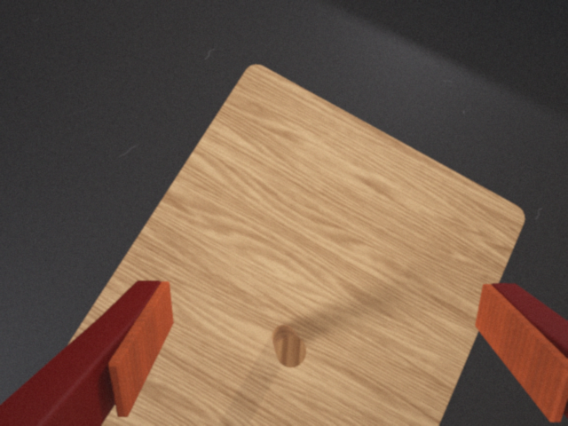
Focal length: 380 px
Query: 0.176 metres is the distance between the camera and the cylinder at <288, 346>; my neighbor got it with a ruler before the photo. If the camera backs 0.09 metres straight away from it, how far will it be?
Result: 0.266 metres
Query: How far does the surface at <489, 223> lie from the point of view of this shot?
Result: 0.246 metres
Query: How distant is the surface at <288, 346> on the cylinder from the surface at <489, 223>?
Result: 0.159 metres
